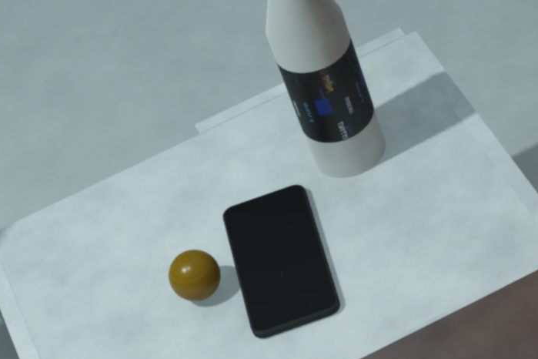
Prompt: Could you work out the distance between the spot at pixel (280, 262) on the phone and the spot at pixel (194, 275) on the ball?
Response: 7 cm

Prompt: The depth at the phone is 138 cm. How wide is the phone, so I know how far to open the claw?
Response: 7 cm

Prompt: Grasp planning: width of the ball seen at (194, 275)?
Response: 4 cm

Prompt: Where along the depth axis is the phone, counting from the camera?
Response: 138 cm

